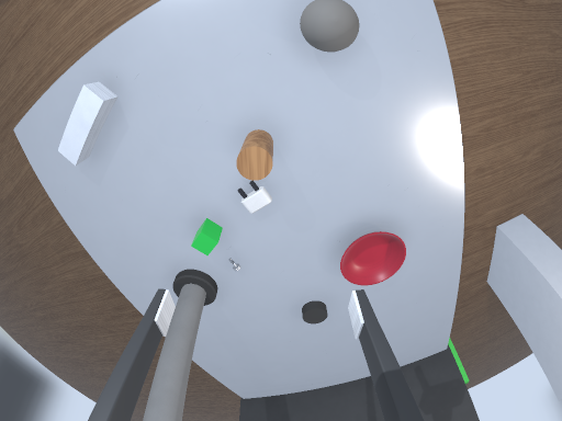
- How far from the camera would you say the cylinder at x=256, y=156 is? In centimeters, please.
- Approx. 29.6 cm.
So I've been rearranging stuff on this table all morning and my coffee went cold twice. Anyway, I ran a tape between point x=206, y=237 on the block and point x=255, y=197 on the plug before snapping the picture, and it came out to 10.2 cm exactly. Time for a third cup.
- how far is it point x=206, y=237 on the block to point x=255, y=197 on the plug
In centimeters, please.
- 10.2 cm.
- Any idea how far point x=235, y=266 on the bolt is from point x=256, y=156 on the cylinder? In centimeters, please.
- Approx. 26.1 cm.
